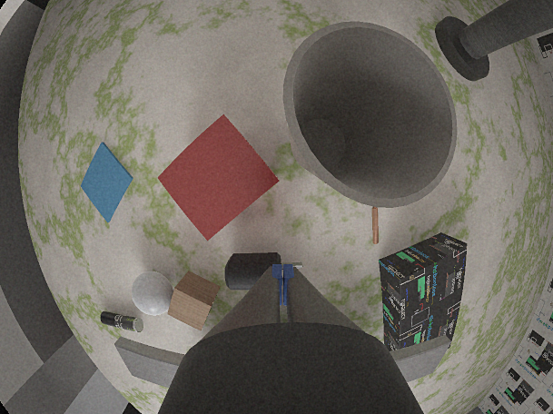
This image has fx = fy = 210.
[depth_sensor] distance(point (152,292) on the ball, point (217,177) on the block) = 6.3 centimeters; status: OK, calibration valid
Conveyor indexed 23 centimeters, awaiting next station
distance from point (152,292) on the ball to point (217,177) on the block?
The 3D distance between point (152,292) on the ball and point (217,177) on the block comes to 6.3 centimeters.
